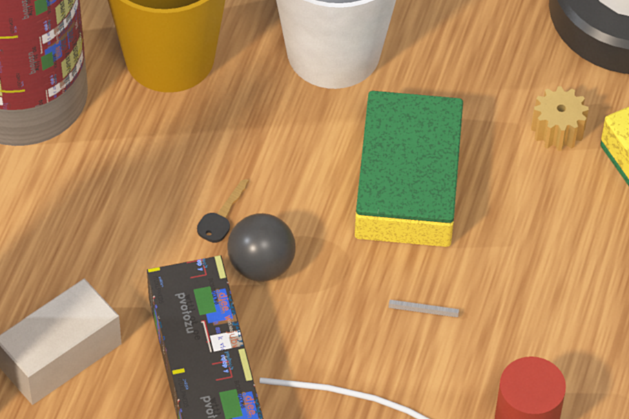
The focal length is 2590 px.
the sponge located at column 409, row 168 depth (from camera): 1.64 meters
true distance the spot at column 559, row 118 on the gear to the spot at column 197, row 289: 0.27 meters
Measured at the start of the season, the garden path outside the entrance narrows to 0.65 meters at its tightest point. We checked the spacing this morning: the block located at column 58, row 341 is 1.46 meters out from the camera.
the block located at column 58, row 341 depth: 1.46 meters
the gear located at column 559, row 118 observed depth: 1.57 meters
